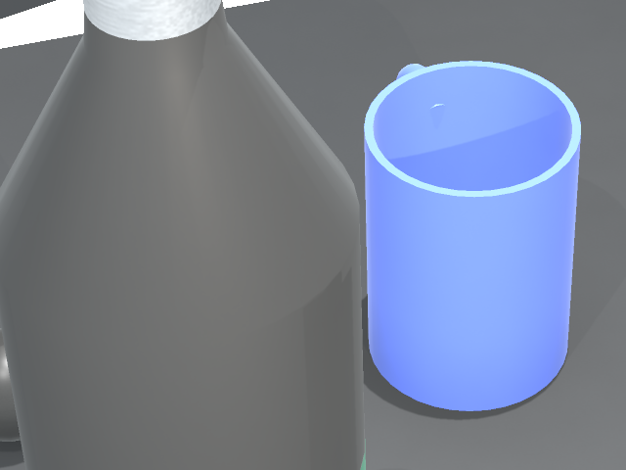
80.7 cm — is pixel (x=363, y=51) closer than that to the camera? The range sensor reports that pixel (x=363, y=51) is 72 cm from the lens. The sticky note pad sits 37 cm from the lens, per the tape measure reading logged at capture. Yep
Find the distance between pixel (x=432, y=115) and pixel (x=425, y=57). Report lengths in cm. I get 12.3 cm.
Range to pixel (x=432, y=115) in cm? It's 59.6 cm away.
